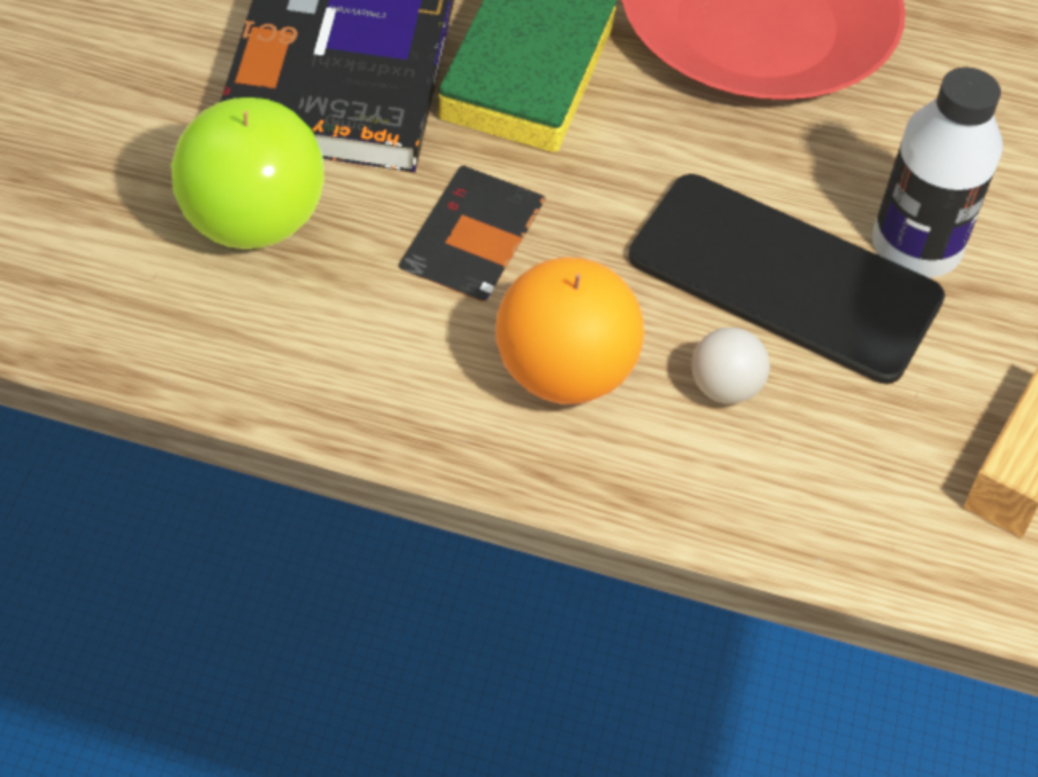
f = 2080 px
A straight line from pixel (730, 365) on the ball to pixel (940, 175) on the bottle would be 152 millimetres long.
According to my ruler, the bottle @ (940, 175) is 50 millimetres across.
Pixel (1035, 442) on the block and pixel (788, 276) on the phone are 166 millimetres apart.
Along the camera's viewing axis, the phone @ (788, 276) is 1150 millimetres out.
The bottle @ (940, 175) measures 50 millimetres across.
